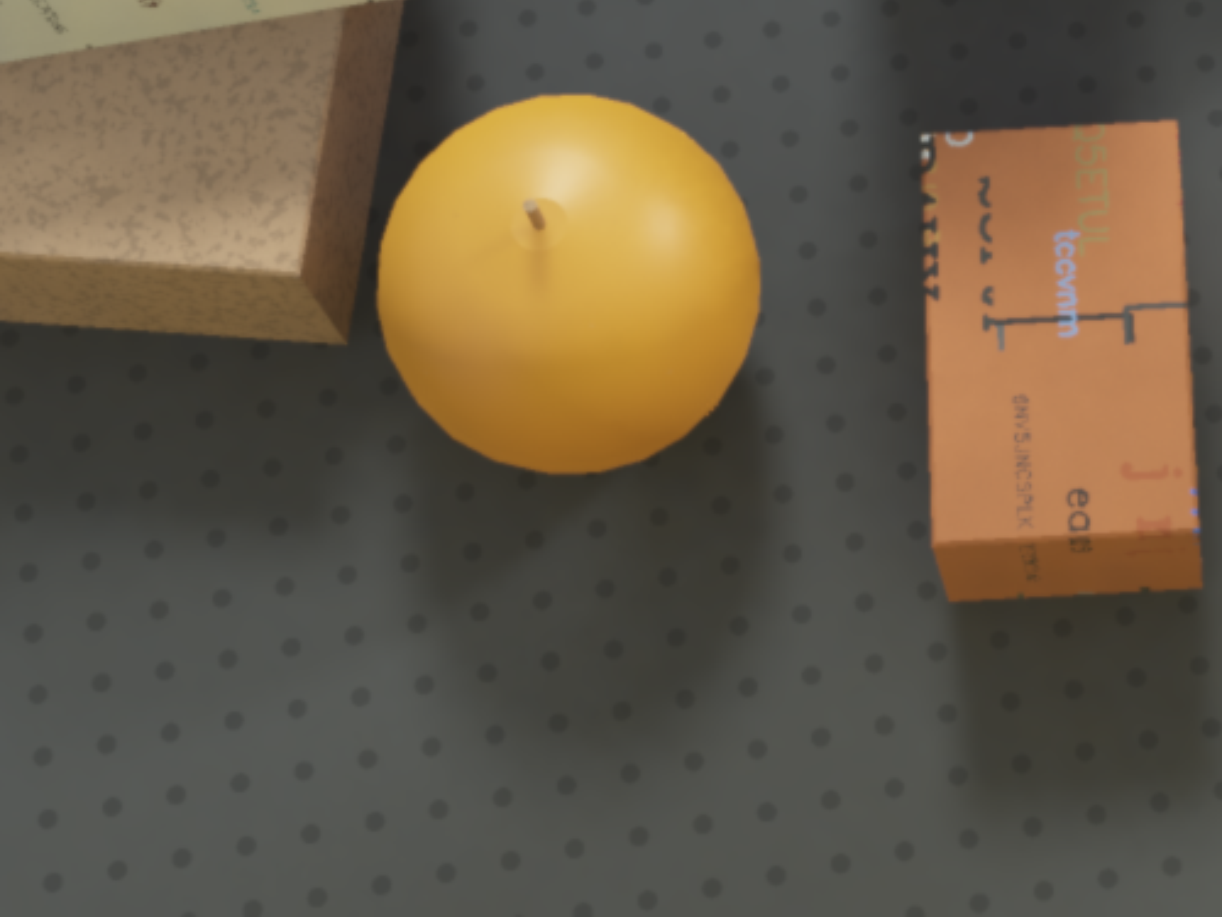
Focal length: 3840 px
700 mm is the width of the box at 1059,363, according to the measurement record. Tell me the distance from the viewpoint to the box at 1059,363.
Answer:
729 mm
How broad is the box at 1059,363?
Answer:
That 700 mm doesn't fit this picture. I'd estimate 49 mm.
